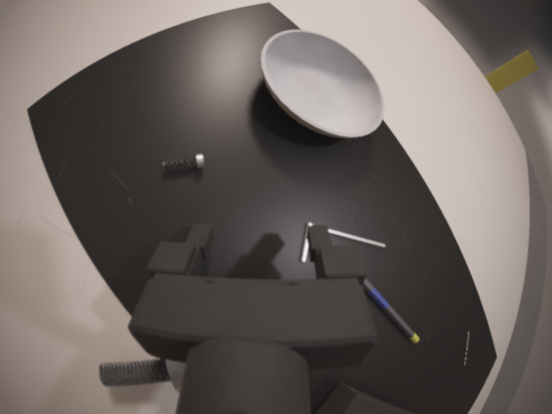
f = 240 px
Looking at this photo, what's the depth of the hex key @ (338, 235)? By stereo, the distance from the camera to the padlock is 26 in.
7.1 in

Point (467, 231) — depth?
9.9 in

